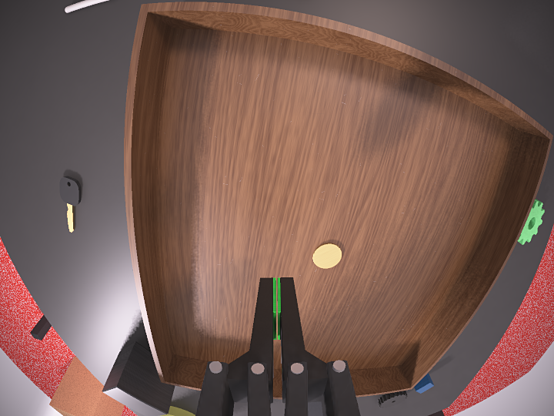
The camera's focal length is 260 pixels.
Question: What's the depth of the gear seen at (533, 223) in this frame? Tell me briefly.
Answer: About 0.177 m.

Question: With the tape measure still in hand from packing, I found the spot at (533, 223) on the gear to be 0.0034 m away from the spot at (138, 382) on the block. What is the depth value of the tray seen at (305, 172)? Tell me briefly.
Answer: Depth: 0.164 m.

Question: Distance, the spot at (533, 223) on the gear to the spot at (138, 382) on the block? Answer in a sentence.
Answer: I think there's been a mix-up: it looks like 0.454 m, not 0.0034 m.

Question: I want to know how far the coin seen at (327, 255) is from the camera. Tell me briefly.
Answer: 0.187 m from the camera.

